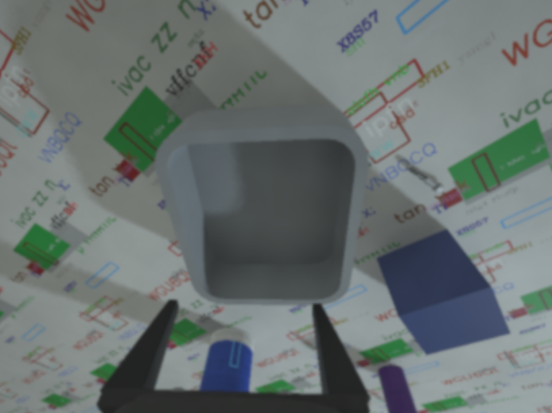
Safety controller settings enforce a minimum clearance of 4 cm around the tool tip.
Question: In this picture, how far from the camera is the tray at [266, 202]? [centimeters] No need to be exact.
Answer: ~21 cm.

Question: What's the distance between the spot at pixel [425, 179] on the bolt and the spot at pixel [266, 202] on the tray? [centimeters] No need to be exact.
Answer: ~11 cm.

